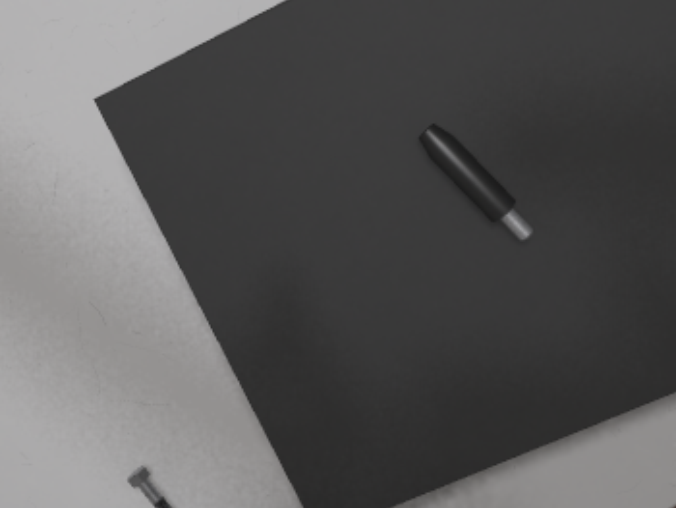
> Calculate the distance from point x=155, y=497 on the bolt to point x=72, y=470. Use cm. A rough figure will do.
4
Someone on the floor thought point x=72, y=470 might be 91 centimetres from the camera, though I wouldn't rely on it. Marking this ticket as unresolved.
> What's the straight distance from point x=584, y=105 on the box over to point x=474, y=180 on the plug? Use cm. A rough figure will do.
4
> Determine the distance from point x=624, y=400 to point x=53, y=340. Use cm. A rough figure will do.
25
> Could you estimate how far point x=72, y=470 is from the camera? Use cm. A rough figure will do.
49
